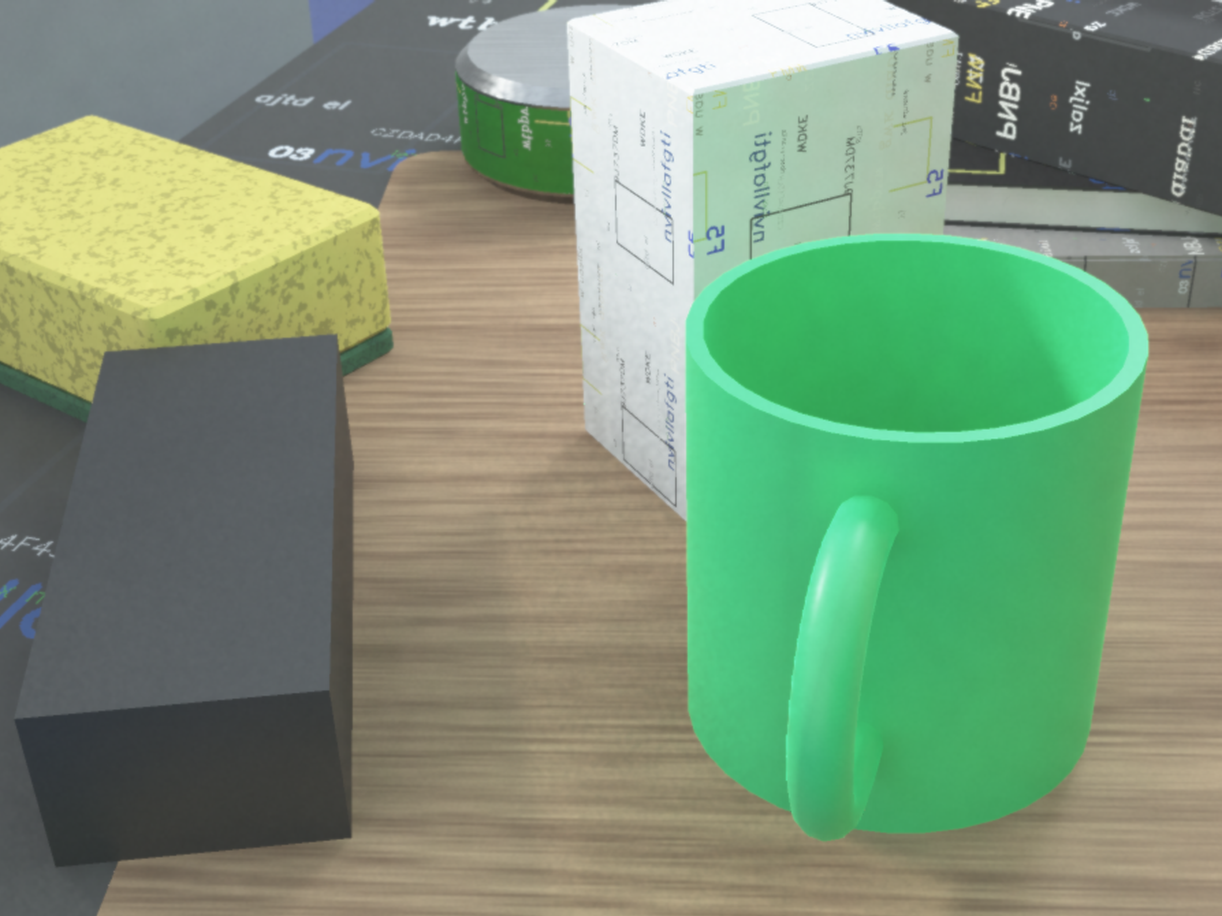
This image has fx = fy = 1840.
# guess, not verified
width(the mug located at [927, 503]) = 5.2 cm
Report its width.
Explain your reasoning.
Depth ≈ 30.9 cm
Endpoints: (686, 539), (1120, 535)
Apparent span = sqrt((1120 - 686)^2 + (539 - 535)^2) = 434 px
Actual span = depth * apparent span / focal length = 30.9 * 434 / 1840 = 7.3 cm
